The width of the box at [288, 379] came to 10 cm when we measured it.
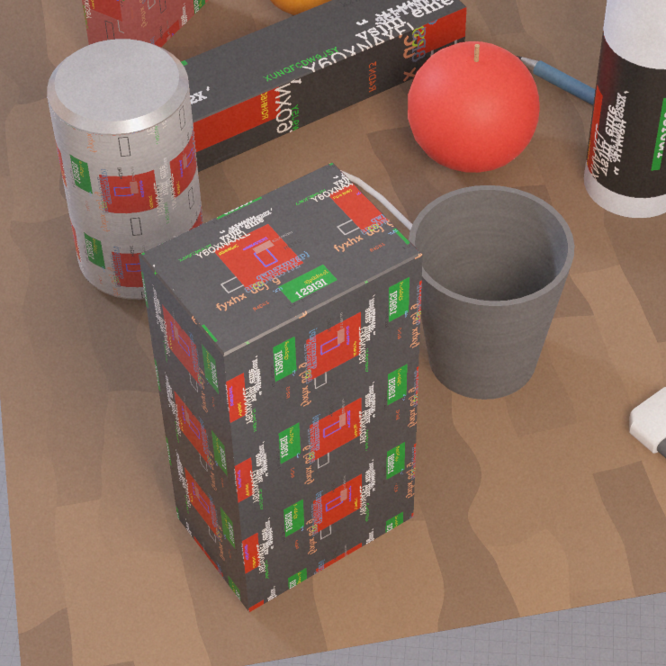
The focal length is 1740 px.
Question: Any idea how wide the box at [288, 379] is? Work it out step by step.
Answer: True size = 10.0 cm (from the question)
No estimate is needed, so the answer is 10.0 cm.
